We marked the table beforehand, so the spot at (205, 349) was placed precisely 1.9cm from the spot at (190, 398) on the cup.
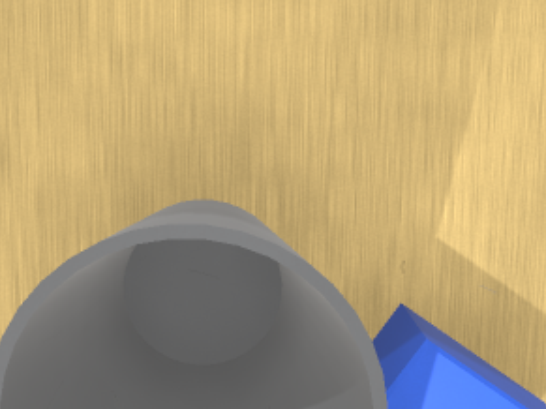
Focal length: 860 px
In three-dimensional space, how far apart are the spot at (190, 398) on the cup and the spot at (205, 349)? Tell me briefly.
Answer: It comes to 1.9cm.
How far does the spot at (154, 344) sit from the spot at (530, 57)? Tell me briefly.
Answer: It comes to 11.8cm.
